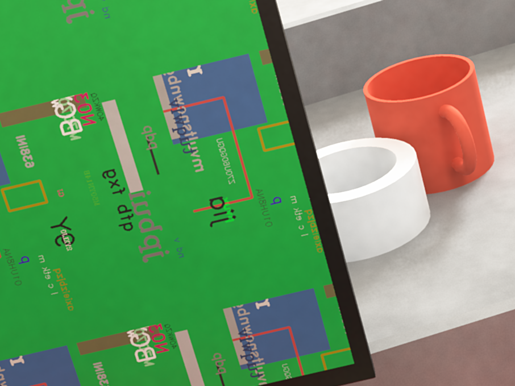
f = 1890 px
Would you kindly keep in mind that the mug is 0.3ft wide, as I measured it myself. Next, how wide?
0.3ft

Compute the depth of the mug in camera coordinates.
5ft

